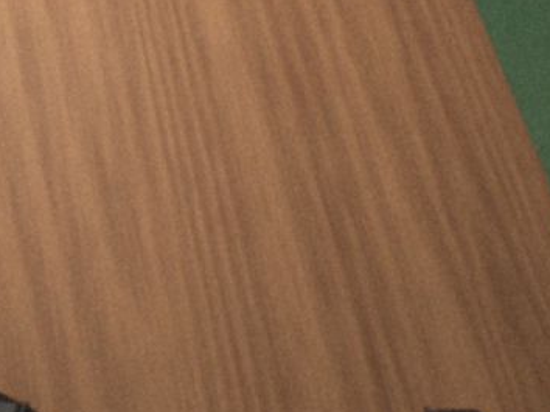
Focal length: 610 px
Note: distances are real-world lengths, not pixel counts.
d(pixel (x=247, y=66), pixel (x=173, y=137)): 7.4 cm
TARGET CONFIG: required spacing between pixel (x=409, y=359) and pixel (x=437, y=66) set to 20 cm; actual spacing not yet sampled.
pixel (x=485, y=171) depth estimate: 42 cm
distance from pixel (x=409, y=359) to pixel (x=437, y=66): 20.9 cm
